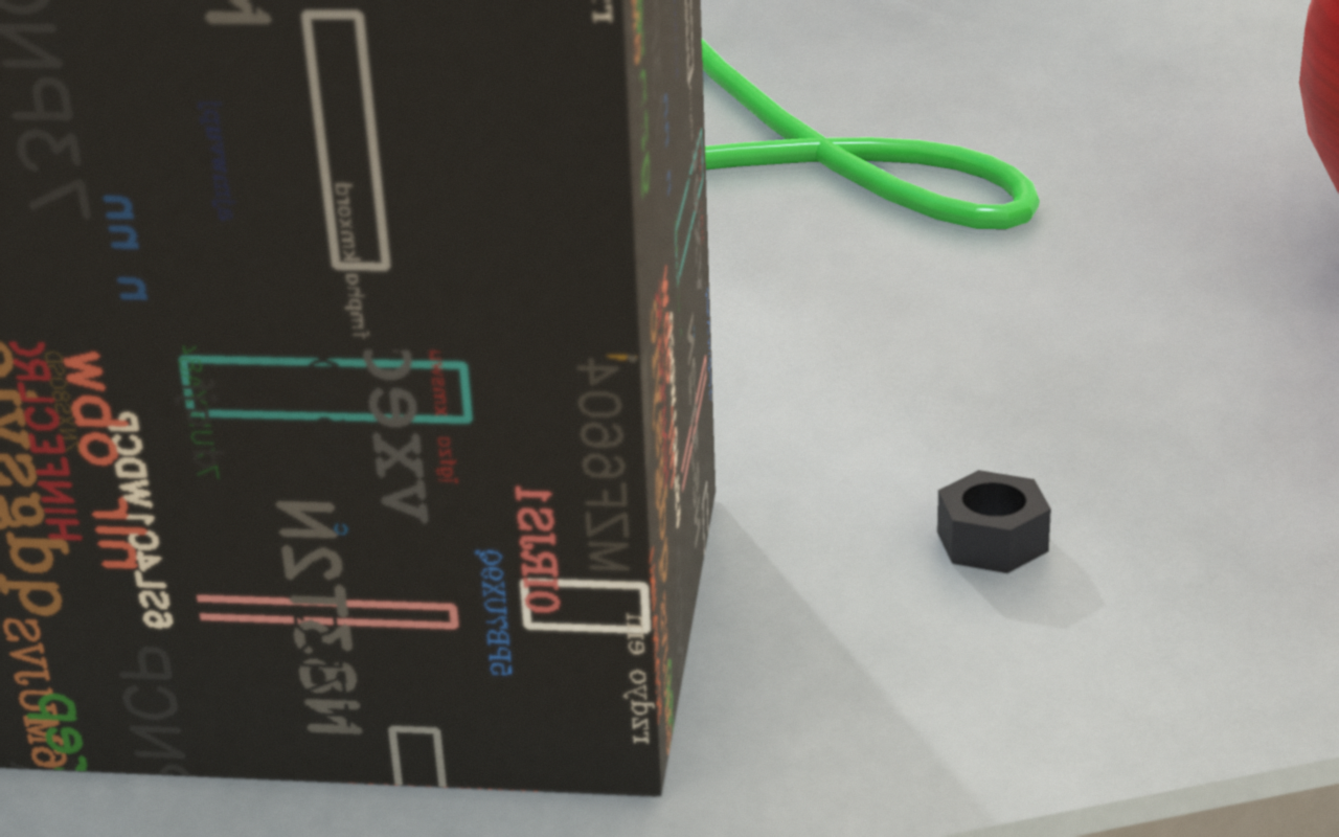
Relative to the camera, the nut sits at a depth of 11 inches.
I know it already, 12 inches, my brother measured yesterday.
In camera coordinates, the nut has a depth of 12 inches.
